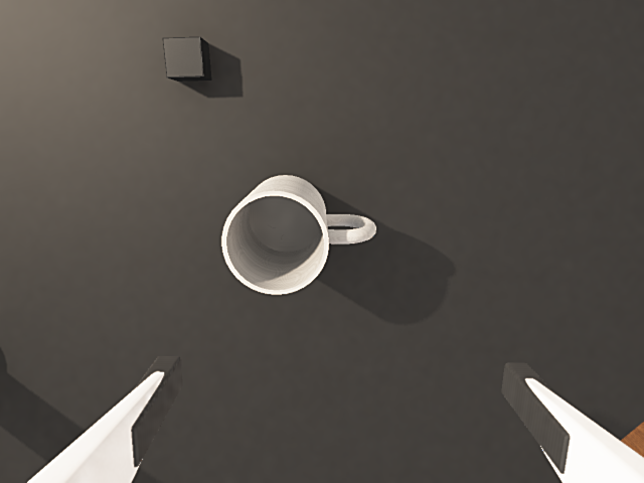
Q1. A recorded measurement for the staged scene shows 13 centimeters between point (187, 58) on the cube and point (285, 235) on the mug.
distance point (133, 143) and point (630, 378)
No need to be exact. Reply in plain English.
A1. Straight line: 42 centimeters.

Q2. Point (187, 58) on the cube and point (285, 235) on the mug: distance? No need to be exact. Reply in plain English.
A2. I'll go with the given 13 centimeters.

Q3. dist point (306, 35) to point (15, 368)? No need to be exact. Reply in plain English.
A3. Straight line: 33 centimeters.

